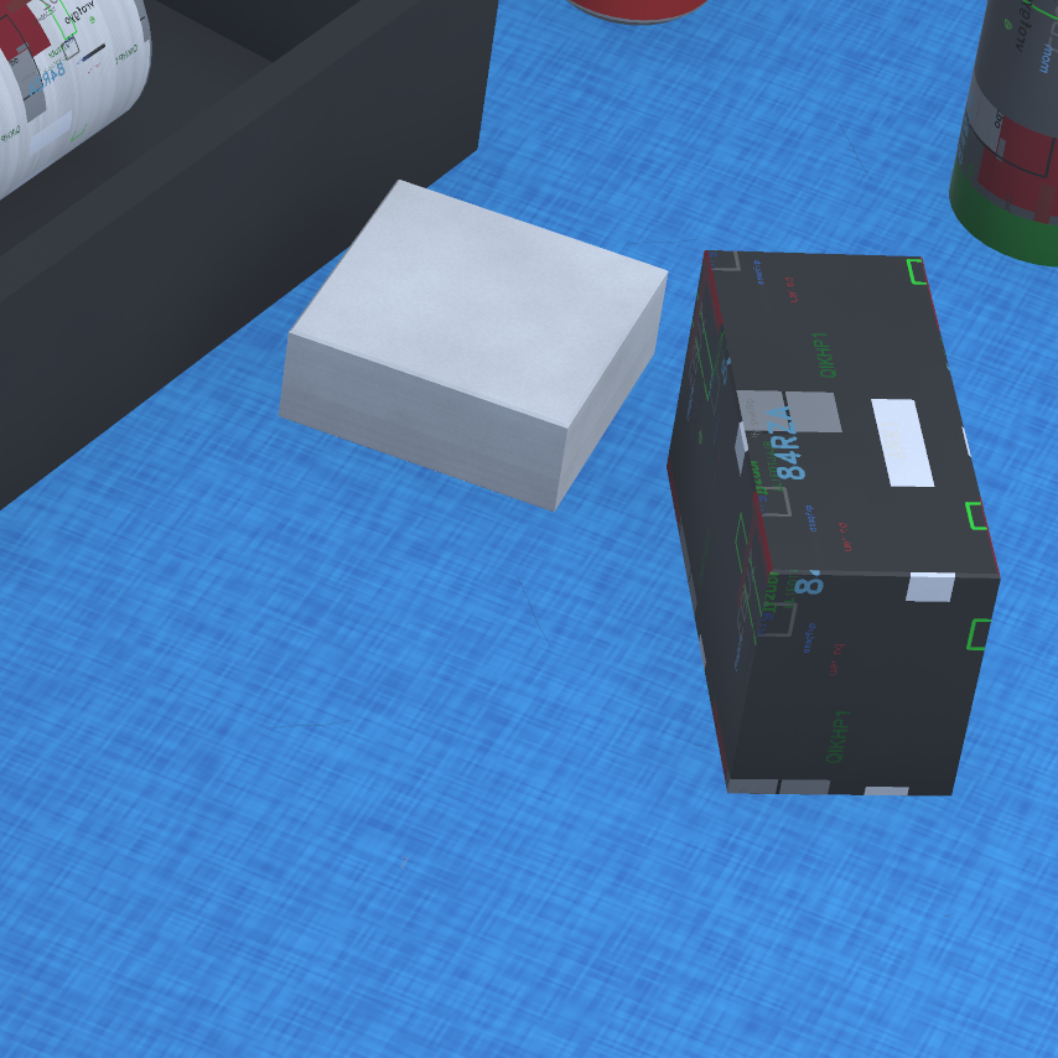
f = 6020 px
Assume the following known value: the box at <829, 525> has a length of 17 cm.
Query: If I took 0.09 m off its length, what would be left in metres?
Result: 0.08 m
